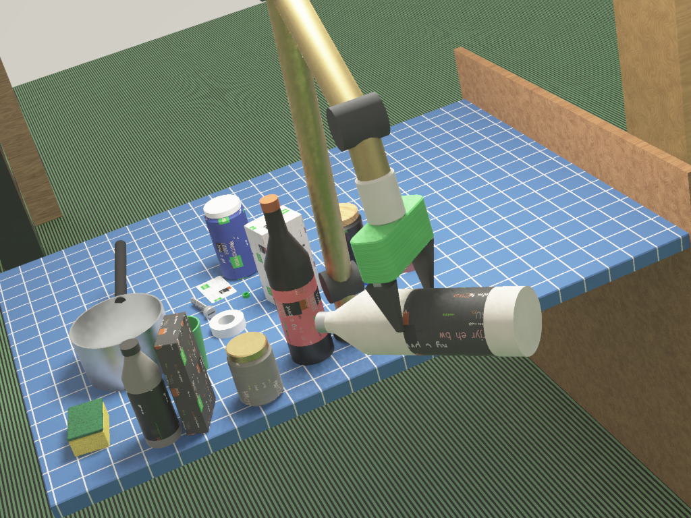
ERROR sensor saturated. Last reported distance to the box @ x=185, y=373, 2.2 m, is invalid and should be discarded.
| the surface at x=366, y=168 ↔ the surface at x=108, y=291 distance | 1.1 m |
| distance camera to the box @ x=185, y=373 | 1.7 m |
